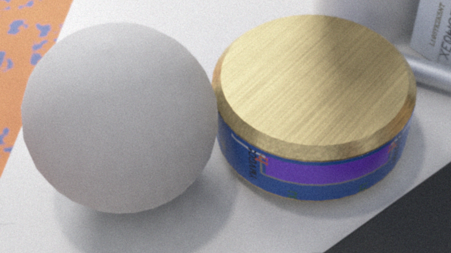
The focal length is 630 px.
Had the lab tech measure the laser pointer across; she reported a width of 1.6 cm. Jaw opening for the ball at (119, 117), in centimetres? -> 6.8cm
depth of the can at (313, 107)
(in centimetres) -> 24.8cm
